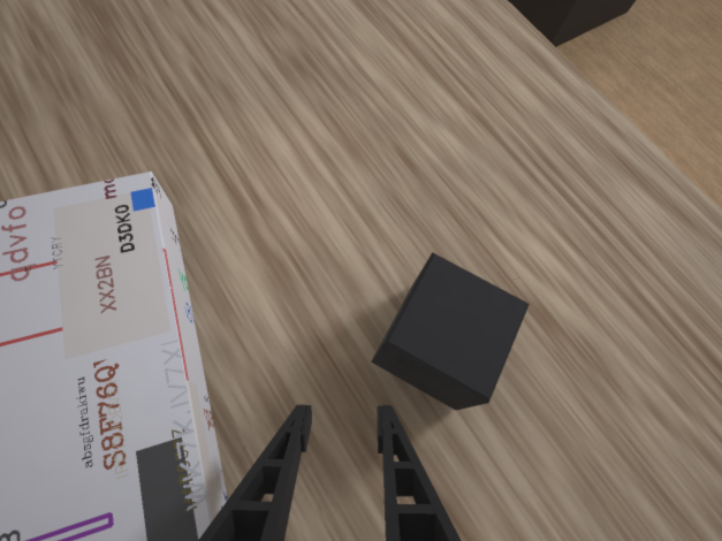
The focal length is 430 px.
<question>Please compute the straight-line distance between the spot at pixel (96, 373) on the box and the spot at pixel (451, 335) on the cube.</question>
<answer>144 mm</answer>
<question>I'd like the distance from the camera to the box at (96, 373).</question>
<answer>171 mm</answer>
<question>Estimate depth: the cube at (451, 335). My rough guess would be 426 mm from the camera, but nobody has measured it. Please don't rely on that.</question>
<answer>177 mm</answer>
